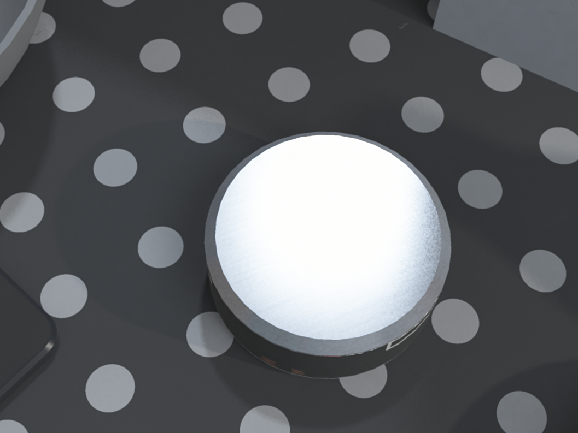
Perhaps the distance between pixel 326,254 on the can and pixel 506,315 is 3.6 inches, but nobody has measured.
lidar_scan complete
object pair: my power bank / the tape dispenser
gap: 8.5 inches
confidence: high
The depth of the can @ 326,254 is 11.9 inches.
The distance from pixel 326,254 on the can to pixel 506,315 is 3 inches.
